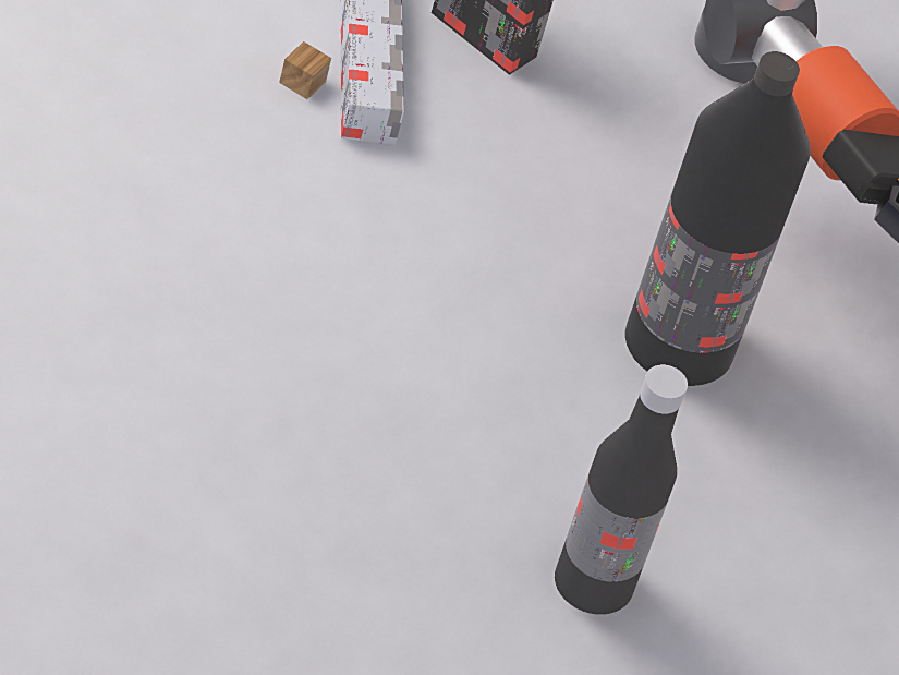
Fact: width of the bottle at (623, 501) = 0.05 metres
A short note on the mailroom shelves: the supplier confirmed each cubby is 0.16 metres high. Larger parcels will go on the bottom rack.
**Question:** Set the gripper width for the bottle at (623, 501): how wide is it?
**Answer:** 0.05 metres.

